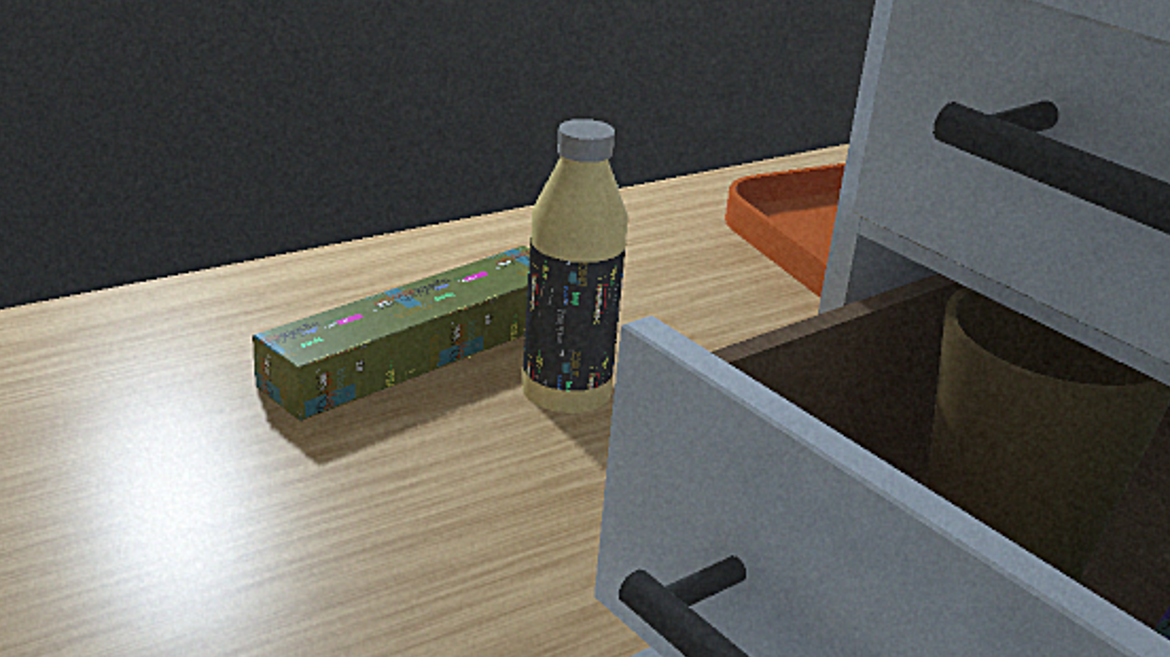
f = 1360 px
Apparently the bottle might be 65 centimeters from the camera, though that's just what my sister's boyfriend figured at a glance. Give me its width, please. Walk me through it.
Distance from the camera ≈ 76.1 cm
Opposite edges: (528, 263), (621, 269)
Size in the image = sqrt((621 - 528)^2 + (269 - 263)^2) = 93 px
Real size = distance from the camera * size in the image / focal length = 76.1 * 93 / 1360 = 5.2 cm
